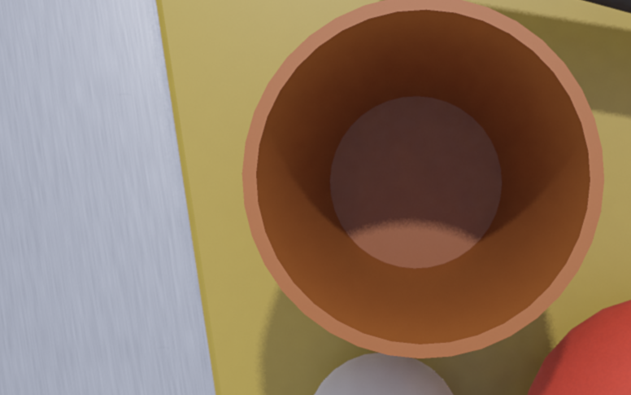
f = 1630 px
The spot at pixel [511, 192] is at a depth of 0.44 m.
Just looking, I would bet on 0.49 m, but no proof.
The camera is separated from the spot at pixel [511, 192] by 0.44 m.
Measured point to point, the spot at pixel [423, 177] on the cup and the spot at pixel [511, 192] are 0.03 m apart.
